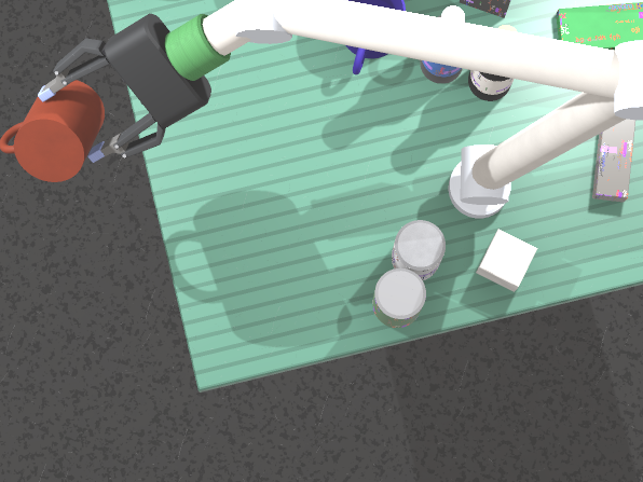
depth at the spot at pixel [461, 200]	7.7 ft.
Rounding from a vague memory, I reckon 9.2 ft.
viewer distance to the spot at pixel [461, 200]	7.7 ft.
